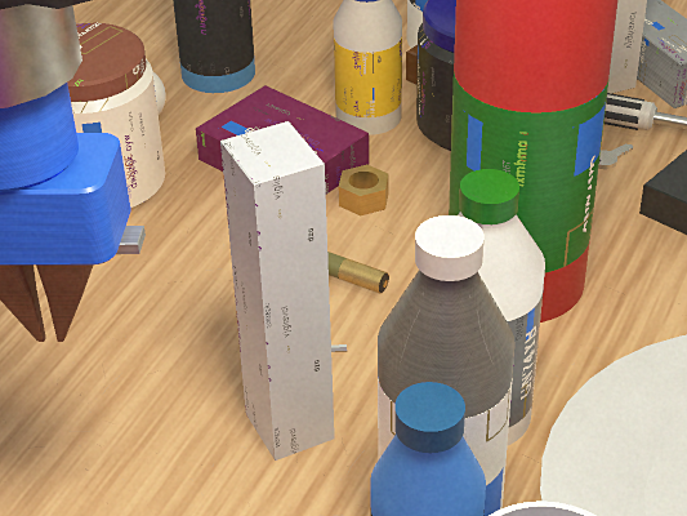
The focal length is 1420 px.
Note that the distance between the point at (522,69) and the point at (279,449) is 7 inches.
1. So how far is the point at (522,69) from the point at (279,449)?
7 inches
